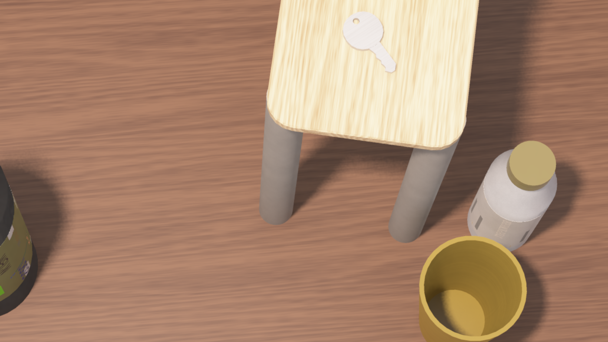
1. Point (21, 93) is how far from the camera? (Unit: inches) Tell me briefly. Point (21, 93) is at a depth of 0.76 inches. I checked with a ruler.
Roughly 51.8 inches. The 0.76 inches figure must have the wrong number or unit.
